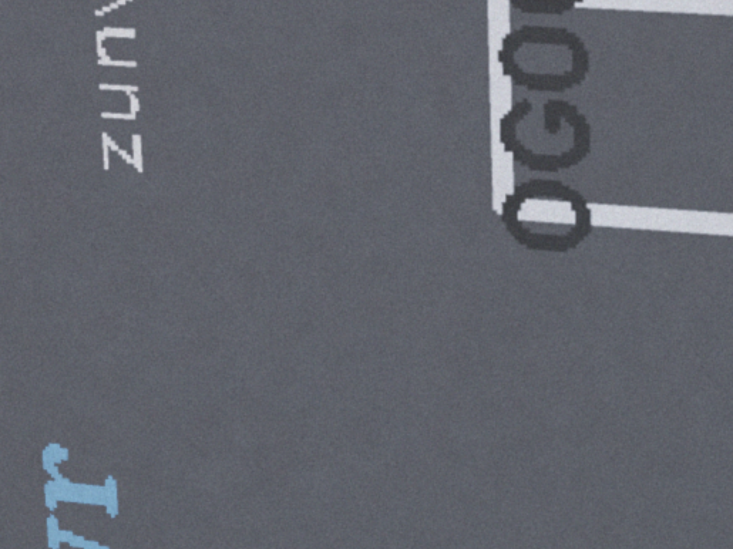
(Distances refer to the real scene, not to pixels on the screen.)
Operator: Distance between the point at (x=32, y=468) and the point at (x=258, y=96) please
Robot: About 2.6 centimetres.
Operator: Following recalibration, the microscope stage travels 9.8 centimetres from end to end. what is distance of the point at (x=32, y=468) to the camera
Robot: 18.7 centimetres.
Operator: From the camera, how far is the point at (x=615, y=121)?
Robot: Roughly 16.9 centimetres.
